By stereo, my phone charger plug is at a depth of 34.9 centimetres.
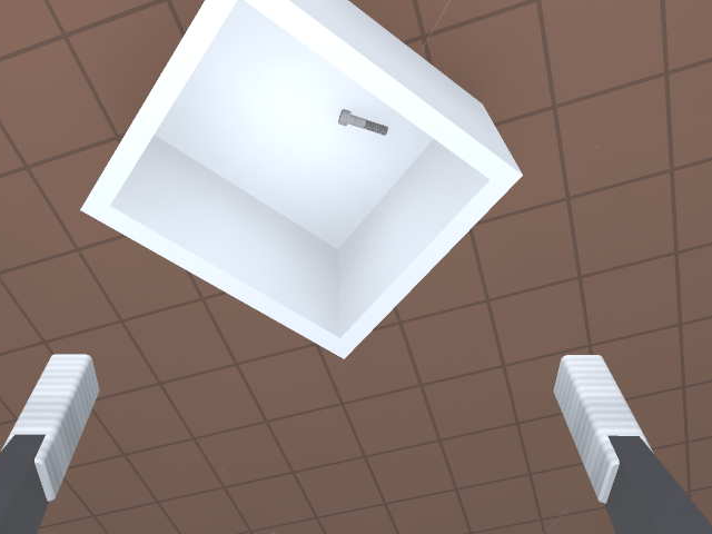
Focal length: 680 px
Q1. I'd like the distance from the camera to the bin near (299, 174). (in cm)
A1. 28.6 centimetres

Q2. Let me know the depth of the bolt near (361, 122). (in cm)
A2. 27 centimetres

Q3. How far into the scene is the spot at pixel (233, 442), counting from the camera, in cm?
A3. 37.8 centimetres

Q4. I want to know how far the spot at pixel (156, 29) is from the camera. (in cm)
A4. 25.4 centimetres

